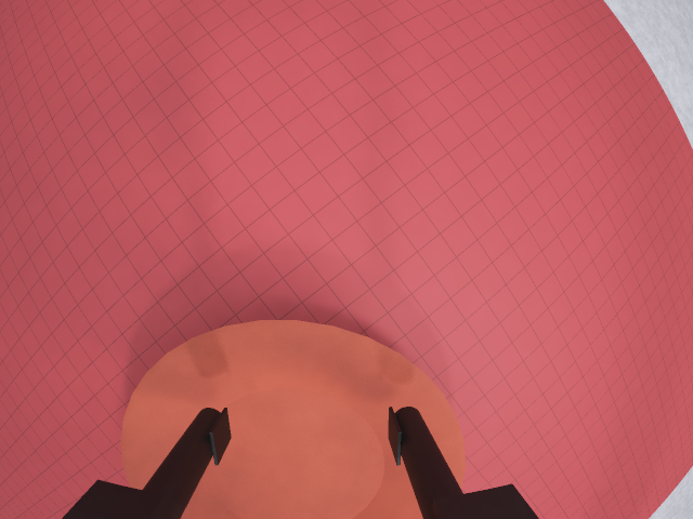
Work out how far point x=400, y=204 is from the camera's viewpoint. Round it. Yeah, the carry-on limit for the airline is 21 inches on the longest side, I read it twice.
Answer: Approx. 6 inches.
